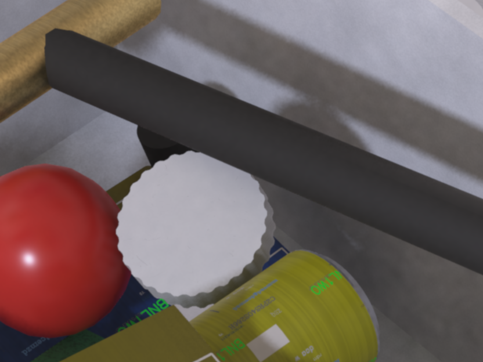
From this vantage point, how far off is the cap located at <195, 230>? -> About 829 mm.
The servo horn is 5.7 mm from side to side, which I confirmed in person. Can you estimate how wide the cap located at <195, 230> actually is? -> About 60 mm.
